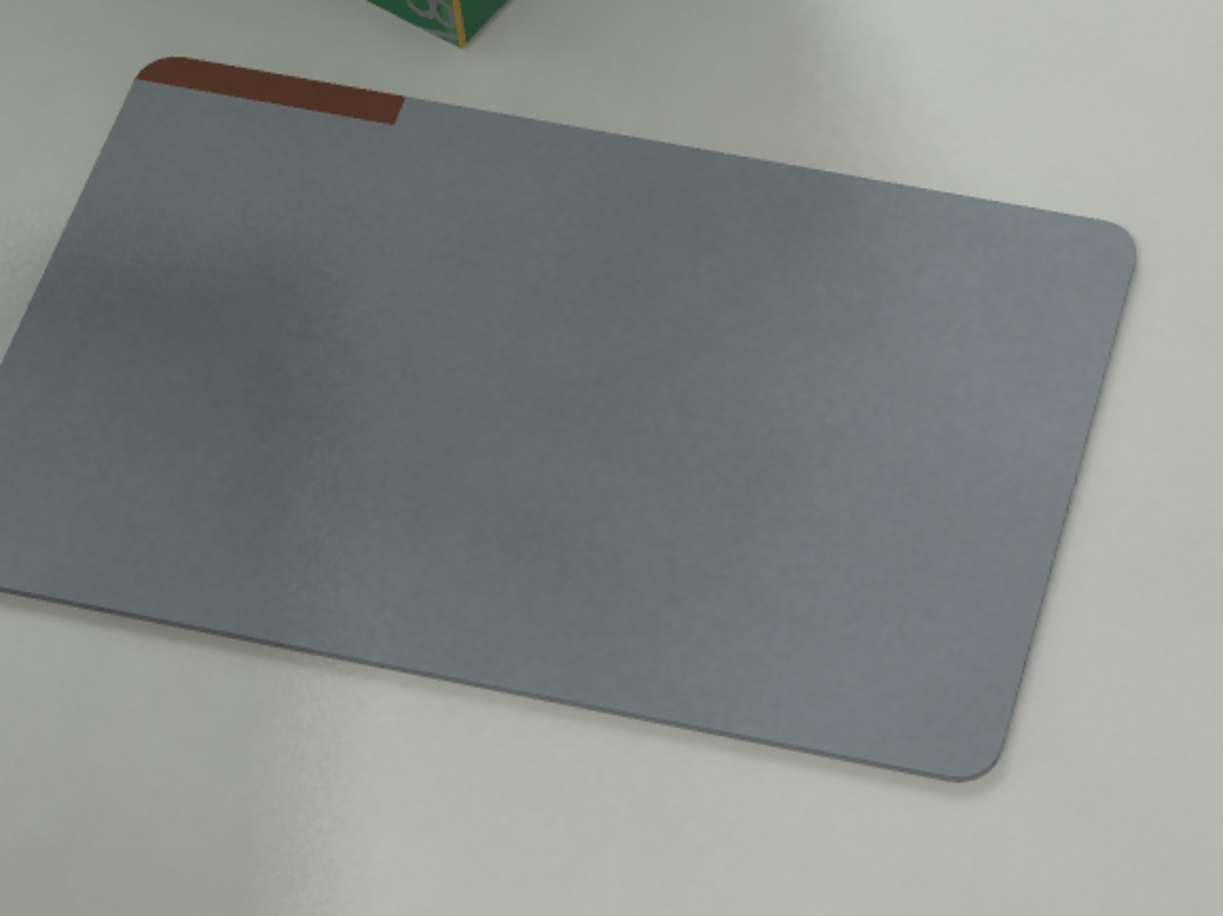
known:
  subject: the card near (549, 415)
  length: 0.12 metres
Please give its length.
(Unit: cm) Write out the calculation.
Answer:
Real span ≈ 12.0 cm, as given
Answer: 12.0 cm
